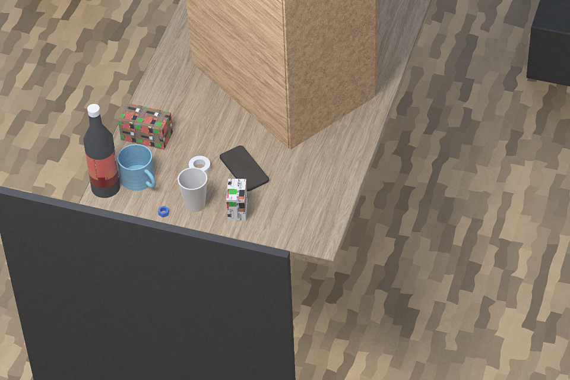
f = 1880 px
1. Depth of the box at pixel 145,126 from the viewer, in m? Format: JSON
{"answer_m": 4.96}
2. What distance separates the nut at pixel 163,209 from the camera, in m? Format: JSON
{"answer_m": 4.87}
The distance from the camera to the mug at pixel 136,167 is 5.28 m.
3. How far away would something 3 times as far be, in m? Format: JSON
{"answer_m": 15.84}
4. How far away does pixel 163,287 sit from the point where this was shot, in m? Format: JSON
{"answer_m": 4.67}
